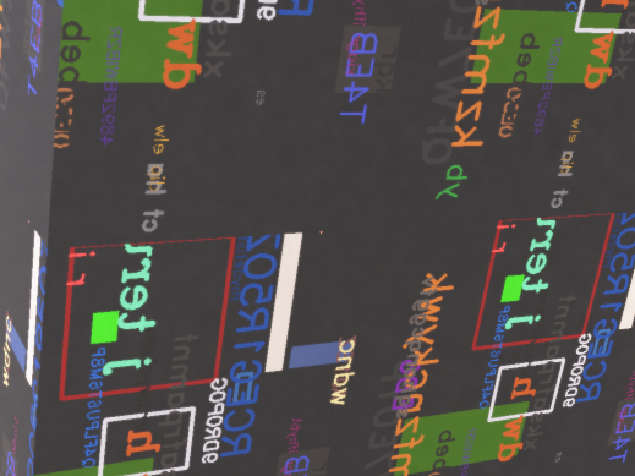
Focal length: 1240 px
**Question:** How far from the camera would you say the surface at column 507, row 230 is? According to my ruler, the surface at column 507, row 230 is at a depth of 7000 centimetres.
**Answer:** Roughly 22.7 centimetres. The 7000 centimetres figure must have the wrong number or unit.

